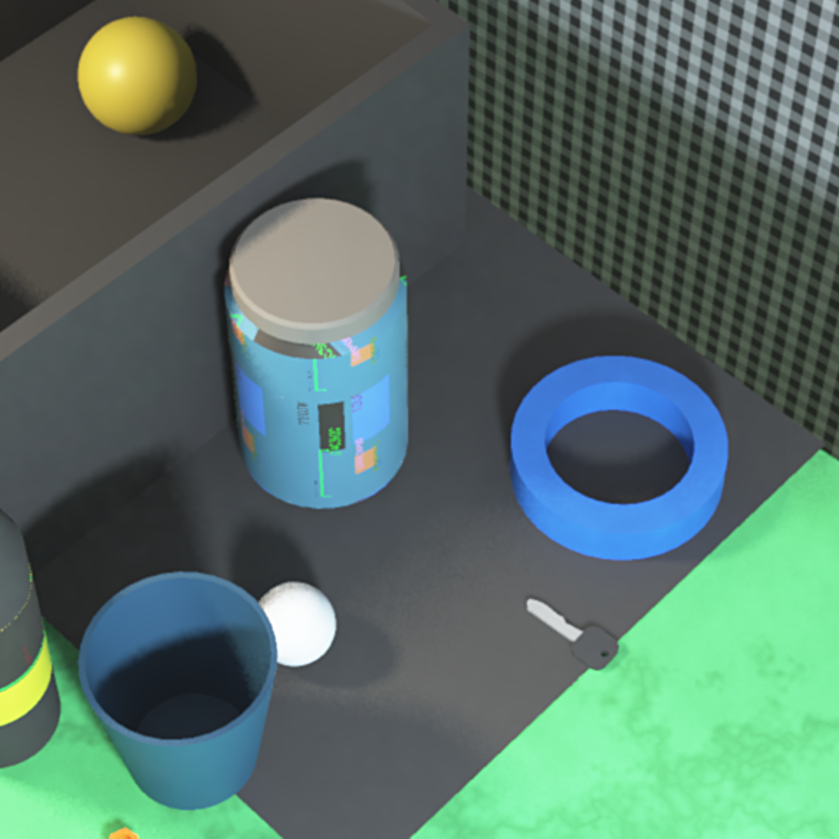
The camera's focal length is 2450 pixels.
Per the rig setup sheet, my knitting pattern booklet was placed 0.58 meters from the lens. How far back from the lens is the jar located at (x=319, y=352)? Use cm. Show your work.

True size: about 8.3 cm
Endpoints: (231, 354), (405, 351)
Apparent size = sqrt((405 - 231)^2 + (354 - 351)^2) = 174 px
Distance = focal length * true size / apparent size = 2450 * 8.3 / 174 = 116.9 cm
